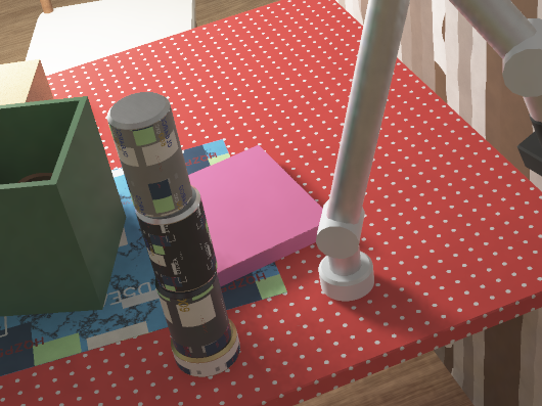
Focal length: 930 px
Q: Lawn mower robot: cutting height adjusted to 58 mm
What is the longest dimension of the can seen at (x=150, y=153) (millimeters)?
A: 133 mm.
